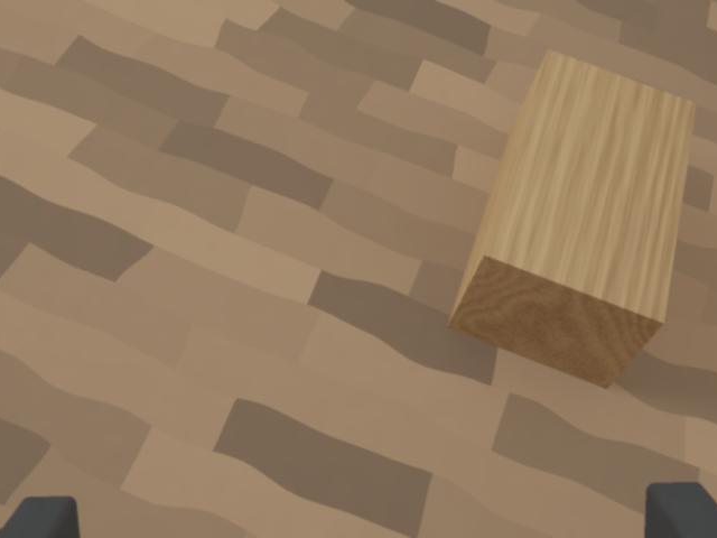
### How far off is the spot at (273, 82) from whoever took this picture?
That's 30 centimetres.

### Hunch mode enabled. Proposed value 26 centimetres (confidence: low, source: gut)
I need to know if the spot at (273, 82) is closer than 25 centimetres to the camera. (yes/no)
no

